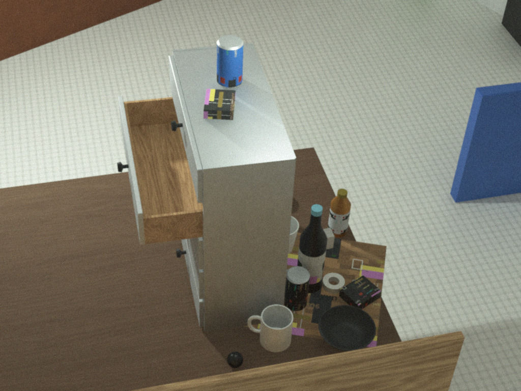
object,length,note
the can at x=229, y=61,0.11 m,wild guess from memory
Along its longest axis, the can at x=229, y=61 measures 0.13 m.
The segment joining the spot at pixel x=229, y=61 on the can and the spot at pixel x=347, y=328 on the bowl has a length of 0.81 m.
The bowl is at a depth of 2.45 m.
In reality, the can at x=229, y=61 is 0.06 m wide.
